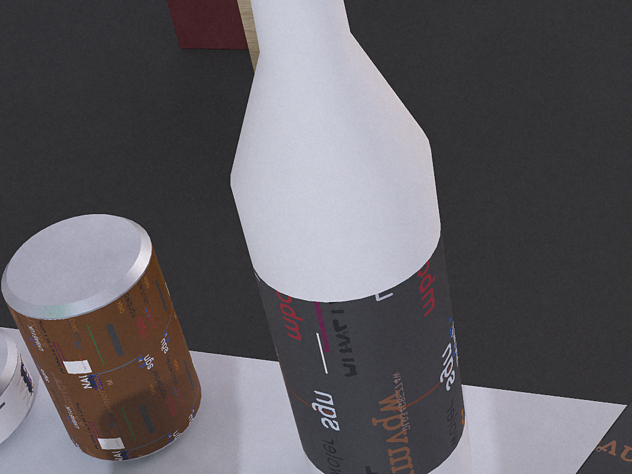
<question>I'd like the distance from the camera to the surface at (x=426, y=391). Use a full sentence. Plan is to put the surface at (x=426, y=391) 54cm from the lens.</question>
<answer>The surface at (x=426, y=391) has a depth from the camera of 45cm.</answer>
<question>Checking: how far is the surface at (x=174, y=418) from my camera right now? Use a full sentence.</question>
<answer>Relative to the camera, the surface at (x=174, y=418) sits at a depth of 56cm.</answer>
